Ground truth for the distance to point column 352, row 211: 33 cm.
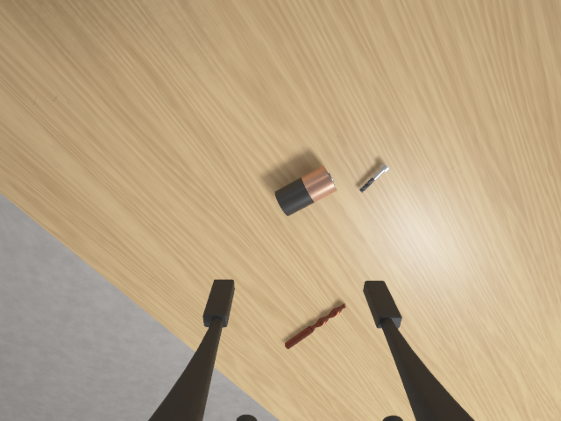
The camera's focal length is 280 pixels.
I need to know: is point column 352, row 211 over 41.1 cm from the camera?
No.
